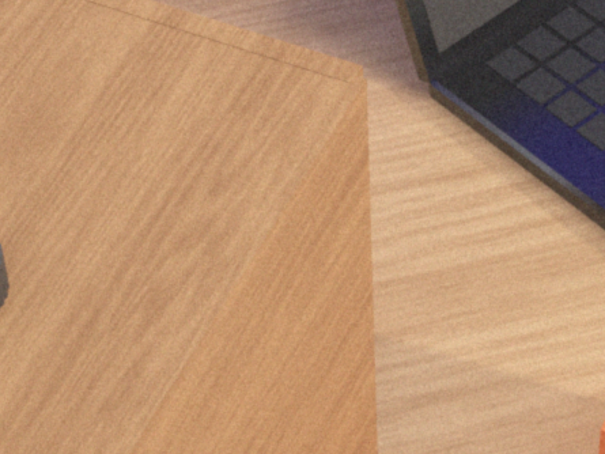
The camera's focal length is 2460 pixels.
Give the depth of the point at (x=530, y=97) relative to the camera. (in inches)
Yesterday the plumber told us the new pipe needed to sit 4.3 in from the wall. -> 42.9 in.
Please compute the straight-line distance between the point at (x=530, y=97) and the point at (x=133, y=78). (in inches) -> 12.3 in.
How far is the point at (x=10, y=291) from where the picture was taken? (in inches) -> 30 in.
